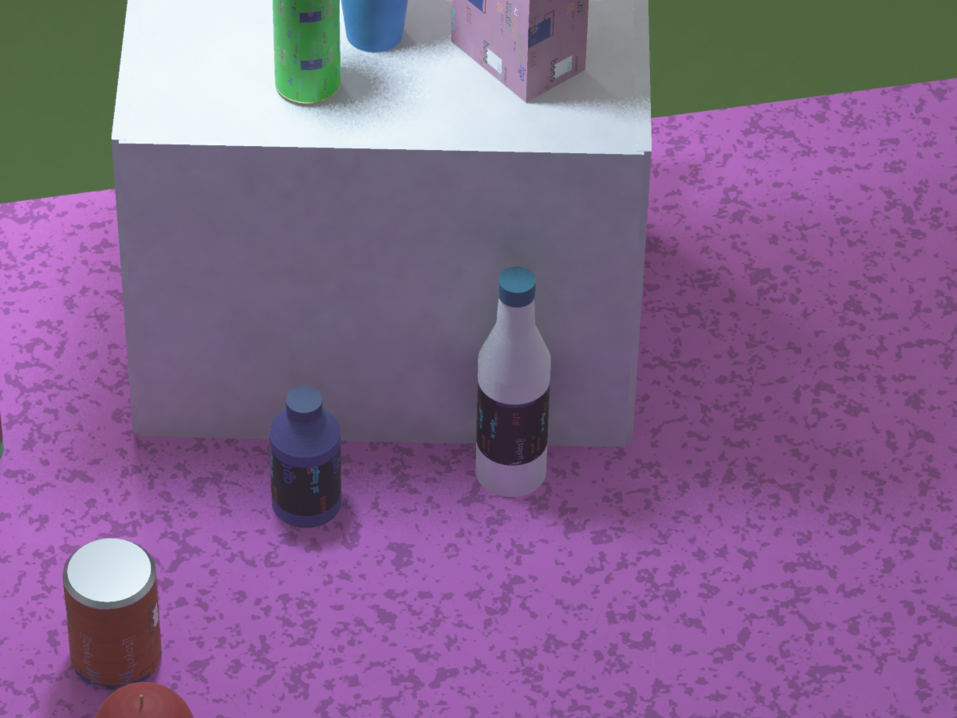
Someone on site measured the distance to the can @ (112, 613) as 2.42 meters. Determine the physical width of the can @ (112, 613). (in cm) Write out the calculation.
Distance from the camera = 242.0 cm, as given
Opposite edges: (66, 617), (158, 610)
Apparent span = sqrt((158 - 66)^2 + (617 - 610)^2) = 92 px
Focal length ≈ 3850 px
True span = distance from the camera * apparent span / focal length = 242.0 * 92 / 3850 = 5.8 cm
